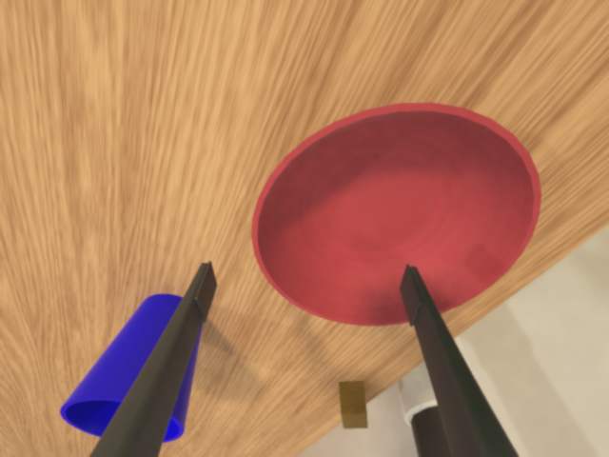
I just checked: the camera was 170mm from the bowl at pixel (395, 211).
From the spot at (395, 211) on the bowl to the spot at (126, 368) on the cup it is 179mm.
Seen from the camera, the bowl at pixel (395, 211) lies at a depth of 170mm.
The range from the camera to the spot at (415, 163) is 151mm.
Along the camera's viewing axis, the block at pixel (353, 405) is 284mm out.
